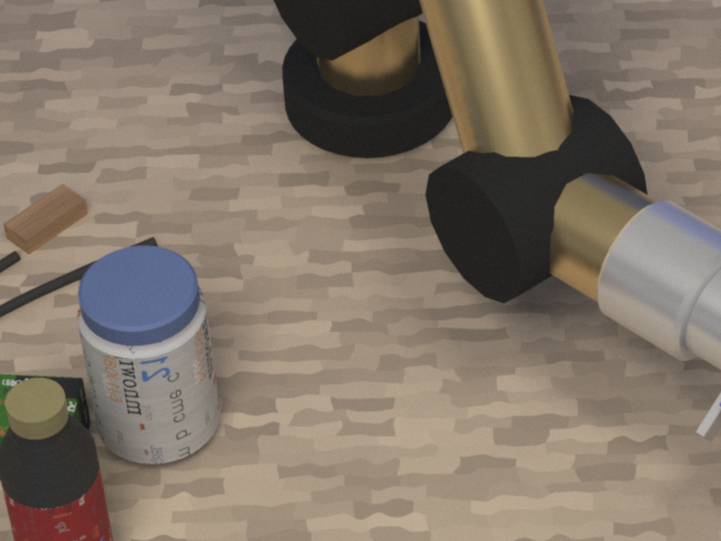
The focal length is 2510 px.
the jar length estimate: 0.12 metres.
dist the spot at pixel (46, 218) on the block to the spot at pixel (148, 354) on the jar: 0.22 metres.
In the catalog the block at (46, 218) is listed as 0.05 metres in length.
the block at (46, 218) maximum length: 0.05 metres.
